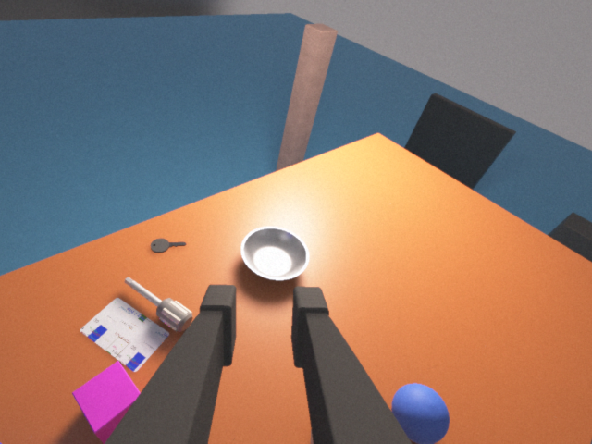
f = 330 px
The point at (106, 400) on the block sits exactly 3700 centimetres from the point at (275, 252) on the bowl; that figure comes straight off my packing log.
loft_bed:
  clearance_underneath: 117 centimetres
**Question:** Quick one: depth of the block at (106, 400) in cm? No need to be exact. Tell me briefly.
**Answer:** 28 centimetres from the camera.

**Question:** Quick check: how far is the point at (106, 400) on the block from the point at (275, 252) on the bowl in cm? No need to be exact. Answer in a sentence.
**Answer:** It looks closer to 28 centimetres, so I'd double-check that 3700 centimetres.

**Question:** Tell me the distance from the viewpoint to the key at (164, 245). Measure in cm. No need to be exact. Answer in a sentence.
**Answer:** I'd estimate 46 centimetres.

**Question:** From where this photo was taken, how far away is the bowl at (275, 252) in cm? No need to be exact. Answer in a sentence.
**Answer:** Its depth is about 49 centimetres.

